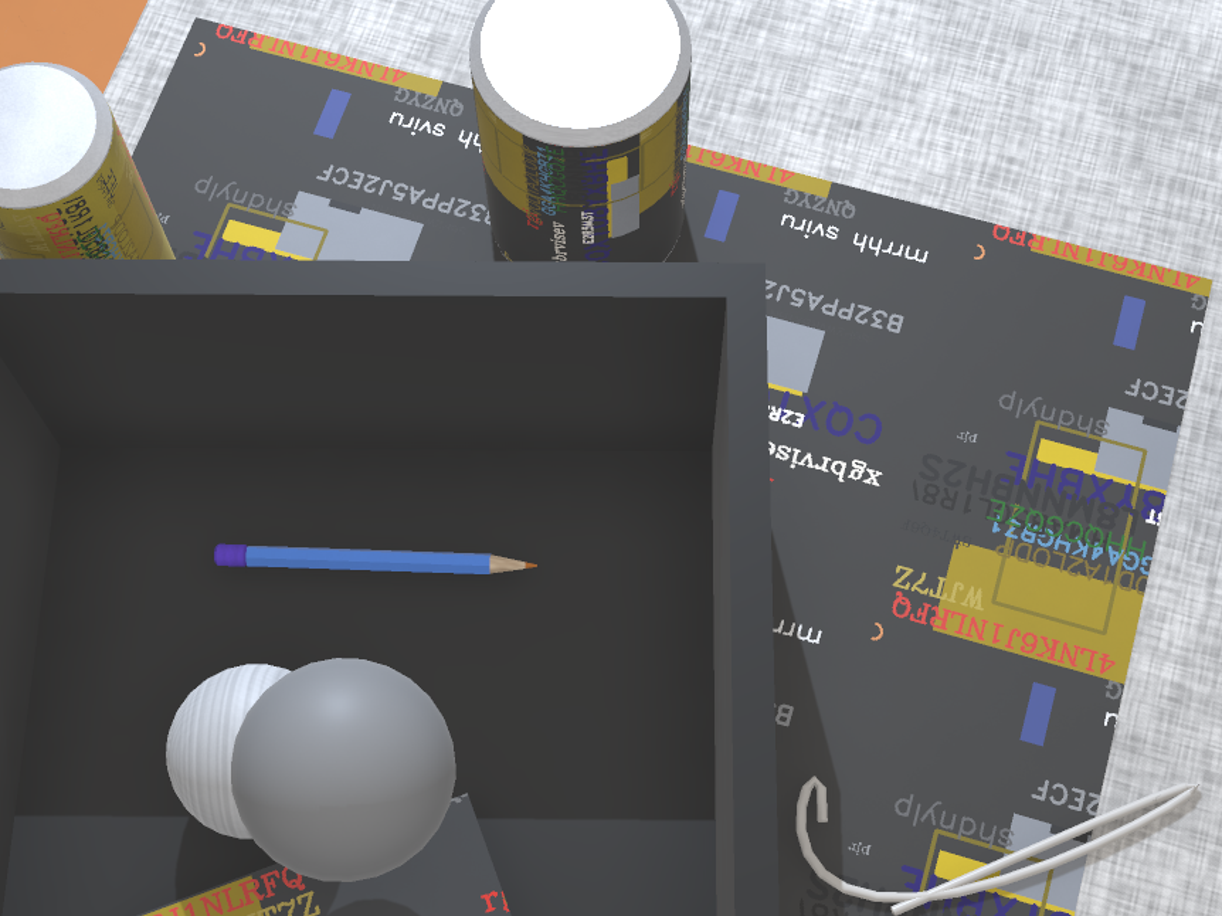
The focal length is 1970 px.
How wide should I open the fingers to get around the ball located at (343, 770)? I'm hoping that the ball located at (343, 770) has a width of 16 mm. 65 mm
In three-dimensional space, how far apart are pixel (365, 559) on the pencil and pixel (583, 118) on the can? 171 mm
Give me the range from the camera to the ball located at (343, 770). 558 mm
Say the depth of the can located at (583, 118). 638 mm
